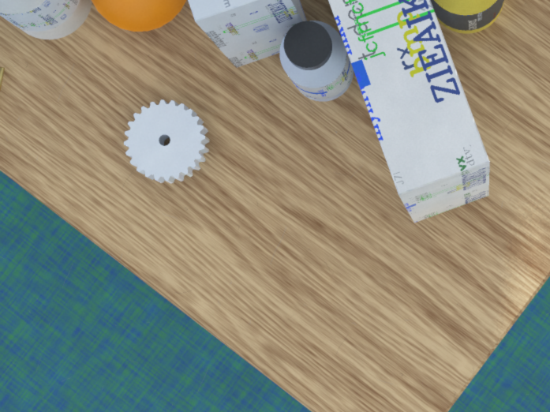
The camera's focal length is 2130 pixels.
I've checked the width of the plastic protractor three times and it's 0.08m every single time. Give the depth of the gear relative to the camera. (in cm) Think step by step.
Physical span ~ 5.2 cm
Edge pixels: (135, 120), (198, 162)
Span in the image = sqrt((198 - 135)**2 + (162 - 120)**2) = 76 px
Depth = focal length * physical span / span in the image = 2130 * 5.2 / 76 = 145.7 cm
